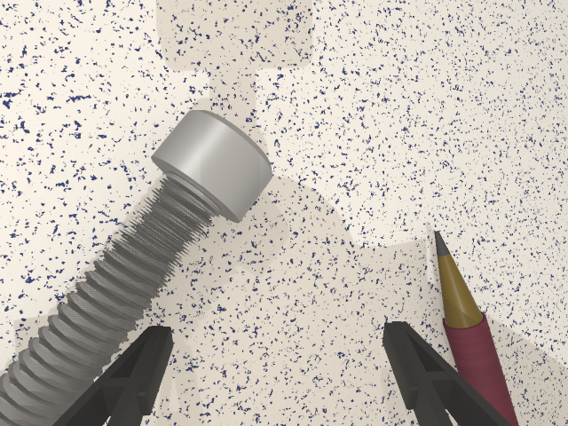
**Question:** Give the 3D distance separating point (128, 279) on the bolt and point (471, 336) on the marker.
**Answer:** I get 12 centimetres.

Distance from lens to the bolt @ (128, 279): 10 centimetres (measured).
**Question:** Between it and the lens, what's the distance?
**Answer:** Depth: 10 centimetres.

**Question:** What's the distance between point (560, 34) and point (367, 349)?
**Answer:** It comes to 17 centimetres.

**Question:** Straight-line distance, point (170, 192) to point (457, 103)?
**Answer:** Straight line: 13 centimetres.

